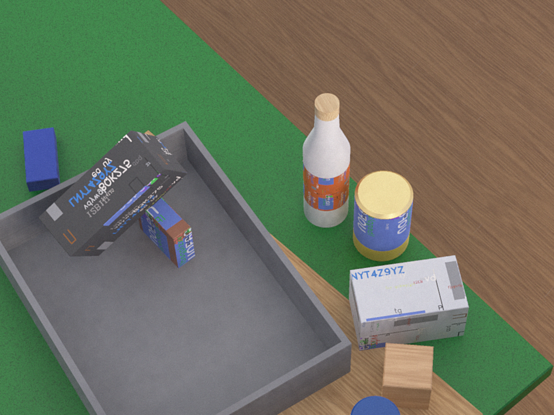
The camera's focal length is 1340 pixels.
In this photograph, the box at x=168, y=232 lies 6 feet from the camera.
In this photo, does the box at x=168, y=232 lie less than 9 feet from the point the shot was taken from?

yes

